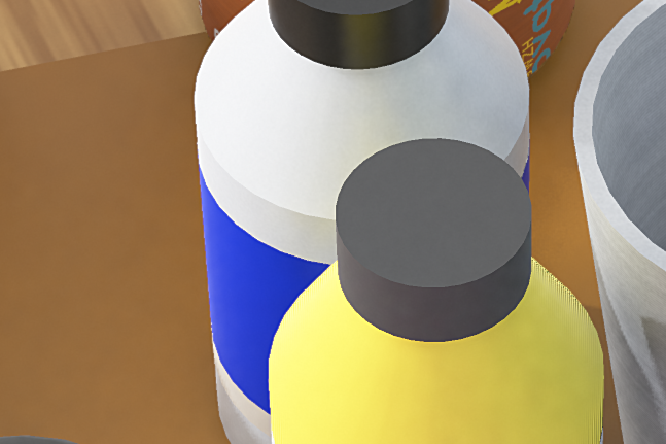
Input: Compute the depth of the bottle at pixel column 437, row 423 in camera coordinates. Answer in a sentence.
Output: The z-distance from the camera to the bottle at pixel column 437, row 423 is 69.8 cm.
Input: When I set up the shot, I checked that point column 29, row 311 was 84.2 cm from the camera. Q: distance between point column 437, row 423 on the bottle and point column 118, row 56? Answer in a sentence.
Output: A string stretched from point column 437, row 423 on the bottle to point column 118, row 56 would measure 20.4 cm.
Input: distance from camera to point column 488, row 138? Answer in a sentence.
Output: The camera sees point column 488, row 138 at a depth of 75.4 cm.
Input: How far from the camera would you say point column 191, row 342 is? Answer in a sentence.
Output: Relative to the camera, point column 191, row 342 sits at a depth of 83.6 cm.
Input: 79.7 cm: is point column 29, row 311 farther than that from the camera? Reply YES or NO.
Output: YES
